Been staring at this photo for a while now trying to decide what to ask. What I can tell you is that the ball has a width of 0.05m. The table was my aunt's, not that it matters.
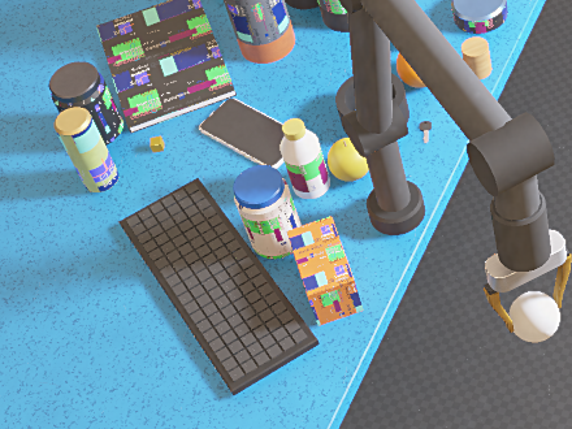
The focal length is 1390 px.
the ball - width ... 0.05m
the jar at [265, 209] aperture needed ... 0.07m
